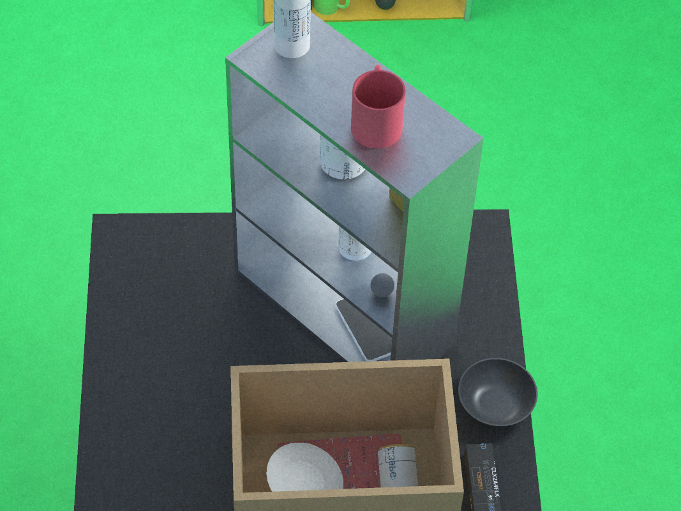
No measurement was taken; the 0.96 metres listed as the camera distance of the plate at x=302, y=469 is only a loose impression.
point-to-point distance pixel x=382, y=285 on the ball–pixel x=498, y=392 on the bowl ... 0.34 metres
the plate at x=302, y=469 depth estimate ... 3.11 metres
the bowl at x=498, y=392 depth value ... 3.26 metres
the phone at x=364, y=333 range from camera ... 3.31 metres
